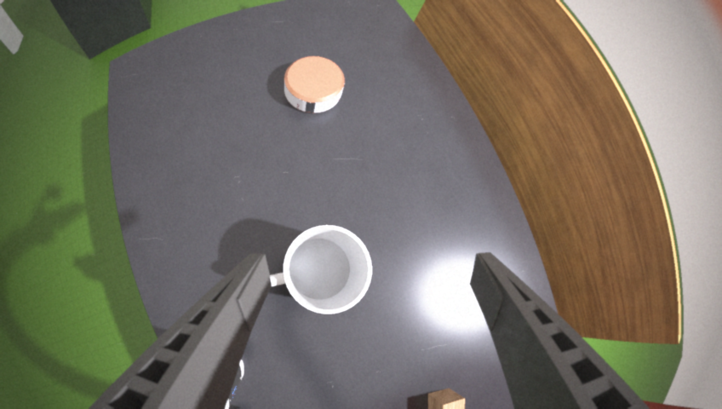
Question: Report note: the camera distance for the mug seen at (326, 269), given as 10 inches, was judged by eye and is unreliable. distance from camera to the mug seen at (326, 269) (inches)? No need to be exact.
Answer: roughly 13 inches

